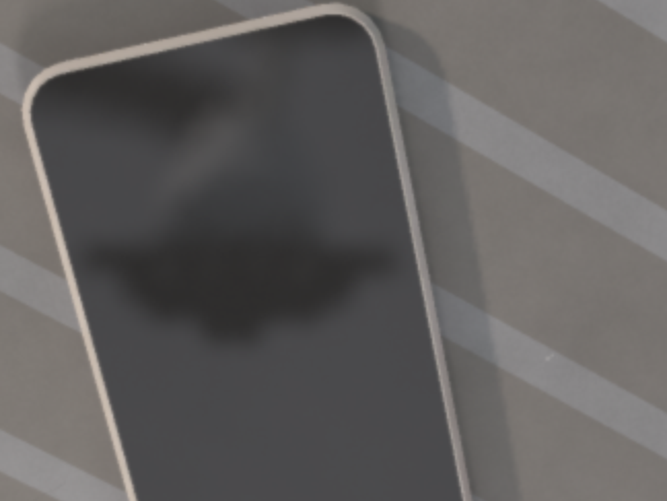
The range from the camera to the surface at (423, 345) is 24.4 cm.
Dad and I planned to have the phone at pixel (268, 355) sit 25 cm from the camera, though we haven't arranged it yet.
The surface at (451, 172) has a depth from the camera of 24.5 cm.
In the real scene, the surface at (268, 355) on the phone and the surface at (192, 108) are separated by 5.3 cm, point to point.
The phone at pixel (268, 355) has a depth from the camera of 24.4 cm.
